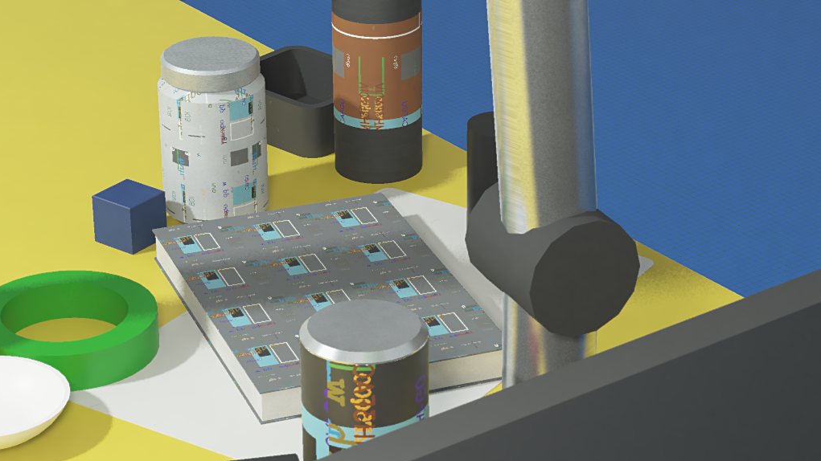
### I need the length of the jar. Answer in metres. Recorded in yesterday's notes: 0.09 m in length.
0.09 m

